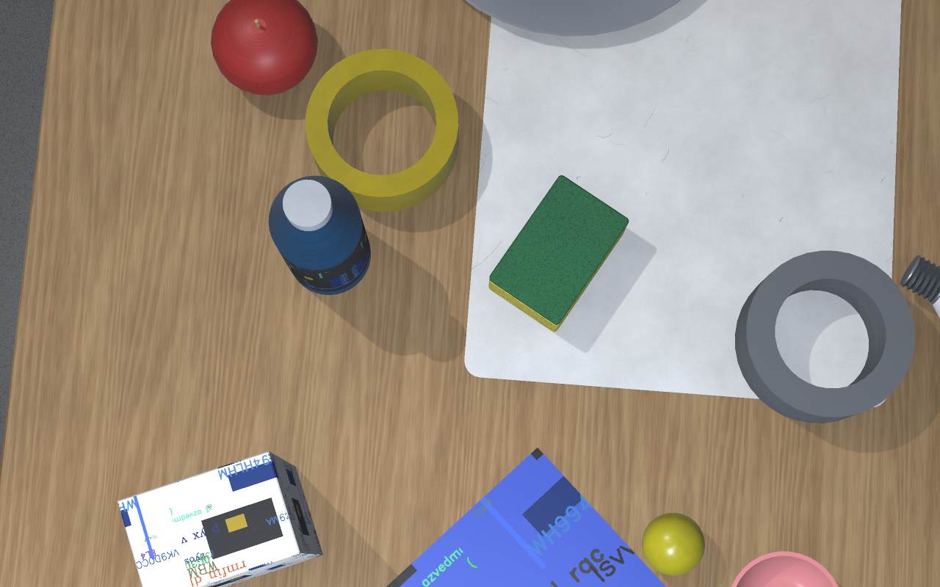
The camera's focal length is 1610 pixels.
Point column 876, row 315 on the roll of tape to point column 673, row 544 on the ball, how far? Roughly 213 millimetres
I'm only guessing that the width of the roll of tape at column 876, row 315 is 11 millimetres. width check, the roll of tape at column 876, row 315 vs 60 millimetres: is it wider Yes
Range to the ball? Roughly 1080 millimetres
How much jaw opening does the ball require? Roughly 42 millimetres
